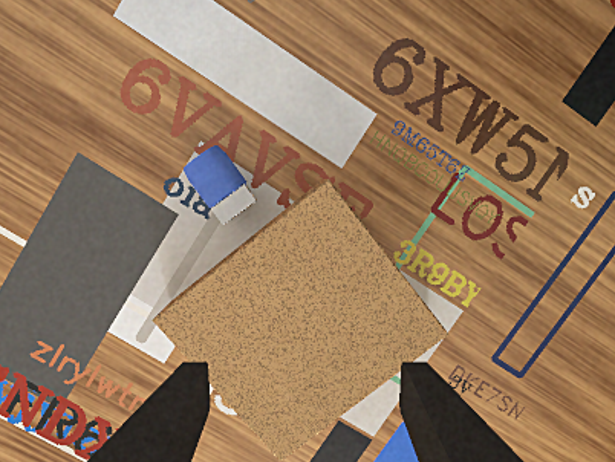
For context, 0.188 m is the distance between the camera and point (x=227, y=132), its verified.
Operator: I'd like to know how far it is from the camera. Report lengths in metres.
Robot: 0.188
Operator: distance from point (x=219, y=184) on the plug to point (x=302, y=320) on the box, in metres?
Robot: 0.068
